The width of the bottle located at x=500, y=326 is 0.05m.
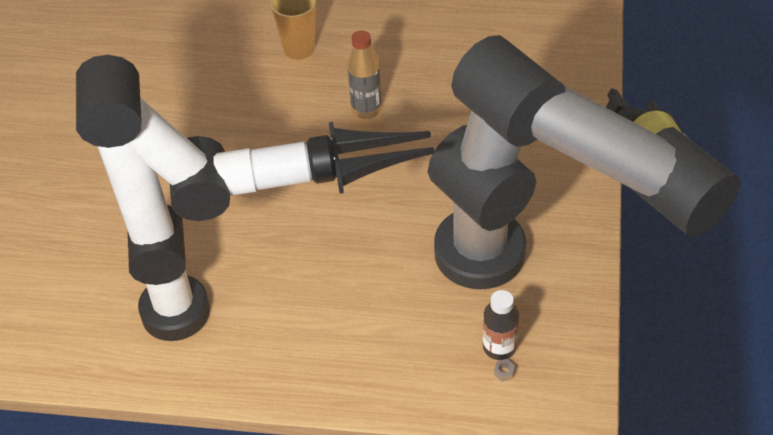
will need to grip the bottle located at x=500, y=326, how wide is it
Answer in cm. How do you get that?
Real span ≈ 5.0 cm (from the question)
So the width is 5.0 cm.
